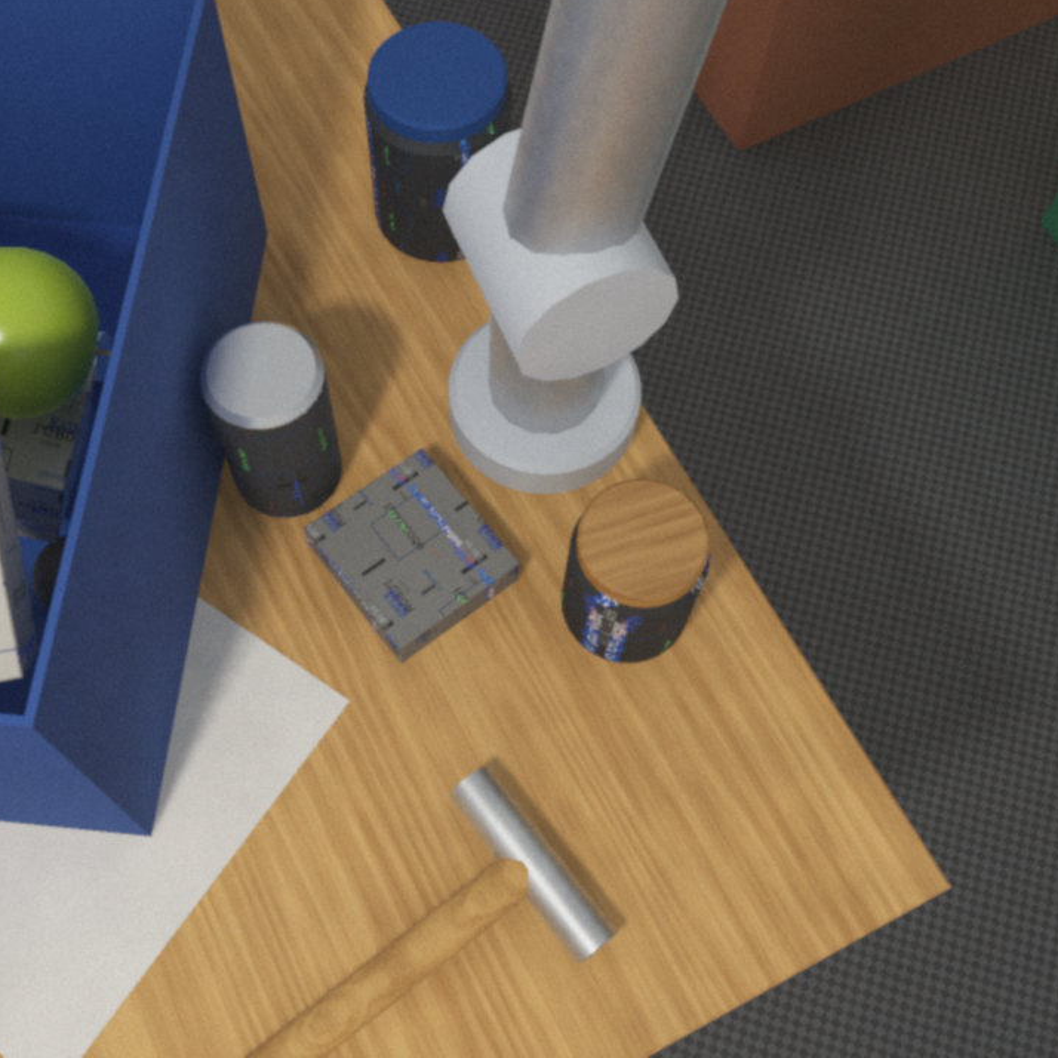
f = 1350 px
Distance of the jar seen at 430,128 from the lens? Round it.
~0.77 m
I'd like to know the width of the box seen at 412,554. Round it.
~0.09 m
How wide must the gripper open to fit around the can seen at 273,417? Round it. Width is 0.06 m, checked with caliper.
0.06 m
